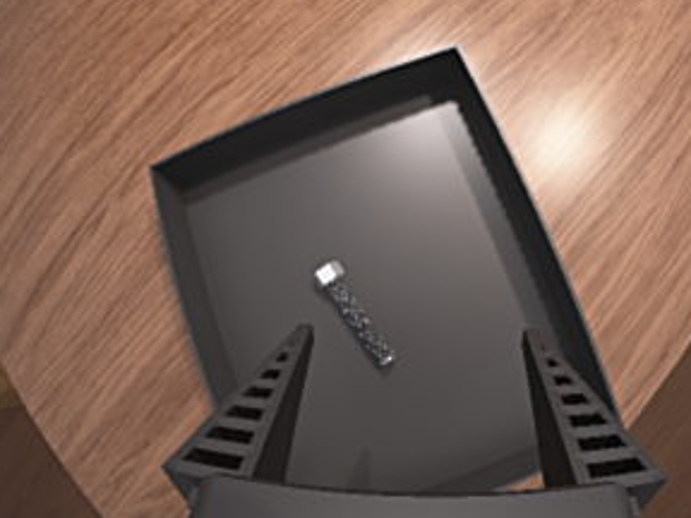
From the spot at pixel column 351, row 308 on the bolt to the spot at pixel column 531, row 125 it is 17 cm.
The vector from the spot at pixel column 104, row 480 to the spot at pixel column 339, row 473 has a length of 19 cm.
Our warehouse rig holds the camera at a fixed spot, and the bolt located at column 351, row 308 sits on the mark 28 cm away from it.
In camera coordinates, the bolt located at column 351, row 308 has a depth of 28 cm.
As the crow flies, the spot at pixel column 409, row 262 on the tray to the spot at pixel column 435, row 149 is 8 cm.
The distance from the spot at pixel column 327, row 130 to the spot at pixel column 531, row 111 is 15 cm.
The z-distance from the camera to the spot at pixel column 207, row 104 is 33 cm.
